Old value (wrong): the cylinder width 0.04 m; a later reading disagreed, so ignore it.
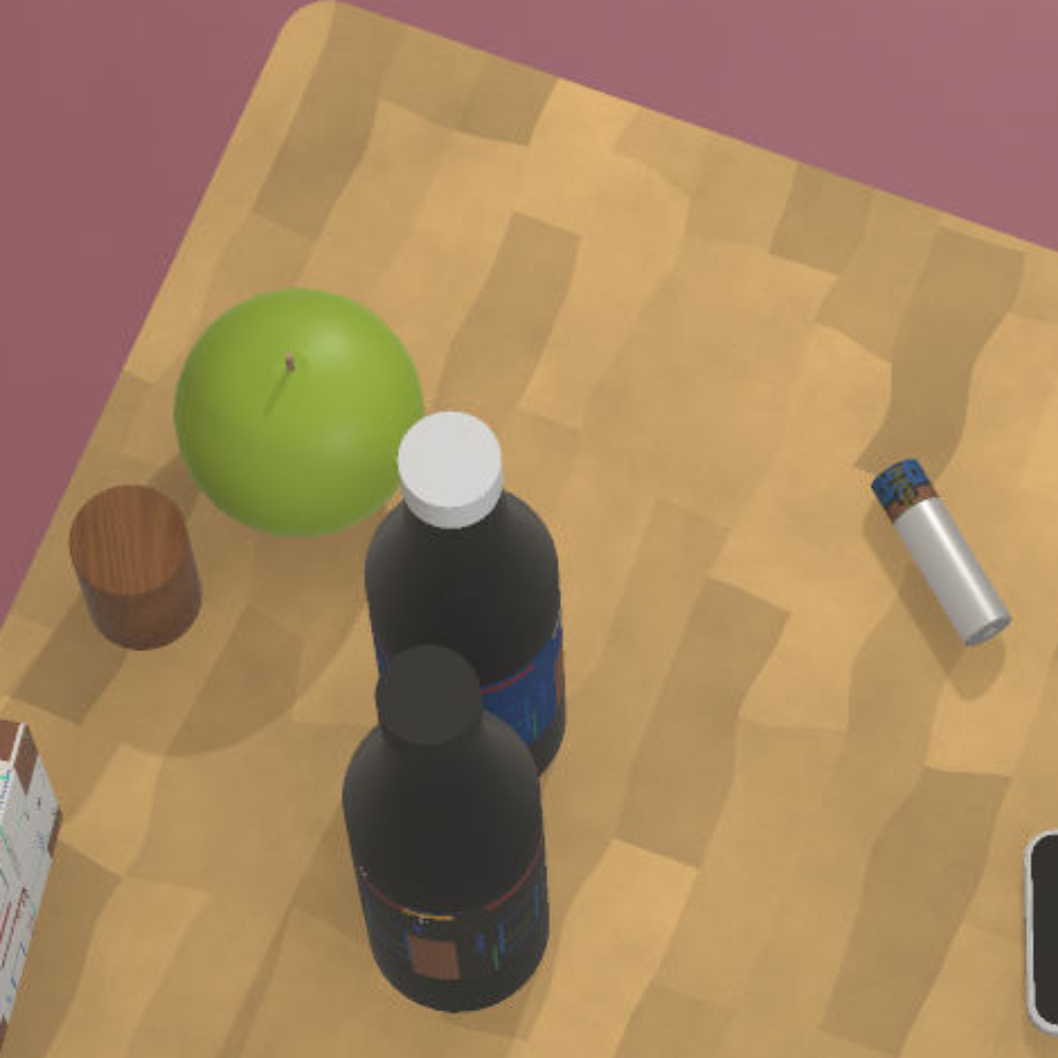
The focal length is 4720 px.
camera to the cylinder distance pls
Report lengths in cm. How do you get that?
Real span ≈ 3.7 cm
Endpoints: (80, 582), (191, 553)
Span in pixels = √((191 - 80)² + (582 - 553)²) = 115 px
Distance = focal length · real span / span in pixels = 4720 · 3.7 / 115 = 151.9 cm
